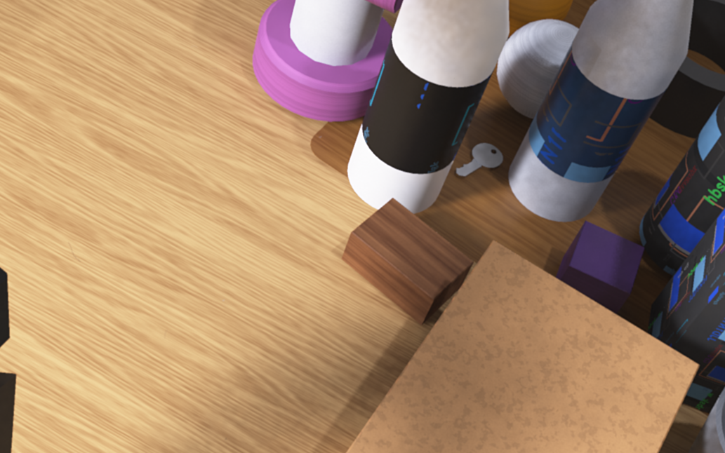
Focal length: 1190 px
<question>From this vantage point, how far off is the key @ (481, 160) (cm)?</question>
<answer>77.3cm</answer>
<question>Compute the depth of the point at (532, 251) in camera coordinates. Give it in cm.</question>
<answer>74.1cm</answer>
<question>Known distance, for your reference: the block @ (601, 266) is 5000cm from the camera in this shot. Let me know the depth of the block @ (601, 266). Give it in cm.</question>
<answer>I think there's been a mix-up: it looks like 69.5cm, not 5000cm.</answer>
